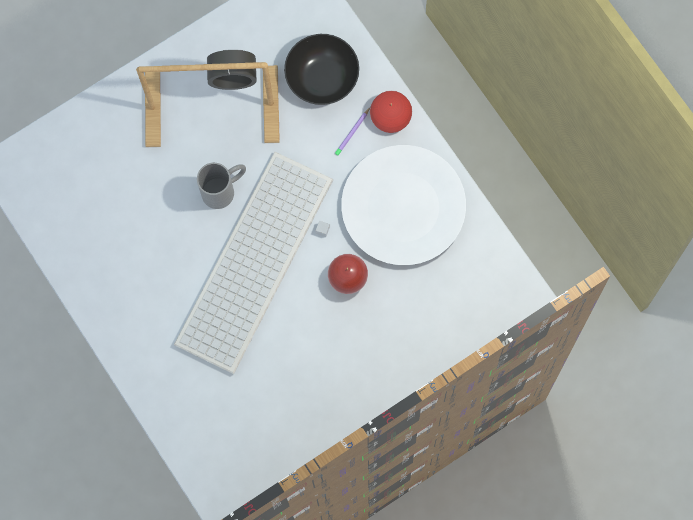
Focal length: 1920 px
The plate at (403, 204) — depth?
~3.78 meters
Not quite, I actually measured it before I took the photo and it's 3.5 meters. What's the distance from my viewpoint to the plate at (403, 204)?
3.5 meters
